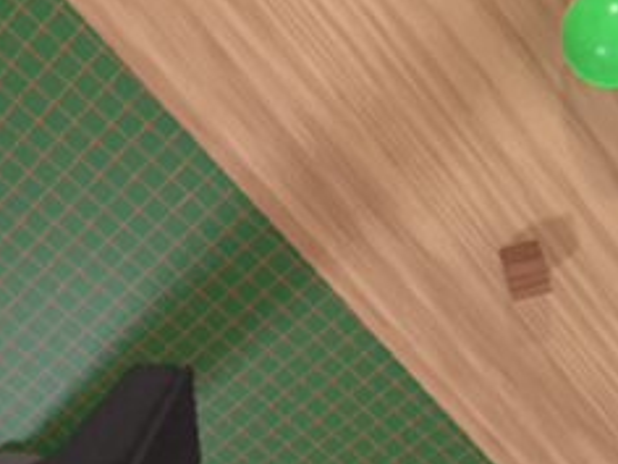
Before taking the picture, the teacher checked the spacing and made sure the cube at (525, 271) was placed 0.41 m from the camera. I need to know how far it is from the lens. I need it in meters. 0.41 m
